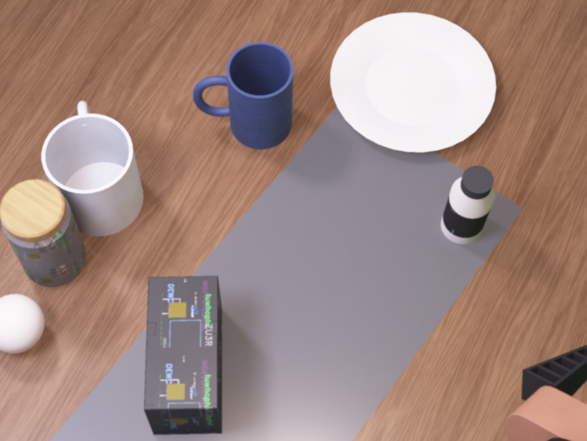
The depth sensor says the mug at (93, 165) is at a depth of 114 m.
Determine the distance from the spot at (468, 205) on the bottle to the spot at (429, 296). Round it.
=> roughly 11 centimeters
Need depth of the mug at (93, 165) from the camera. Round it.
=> Roughly 114 centimeters. The 114 m figure must have the wrong number or unit.
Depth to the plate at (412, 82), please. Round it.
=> roughly 119 centimeters
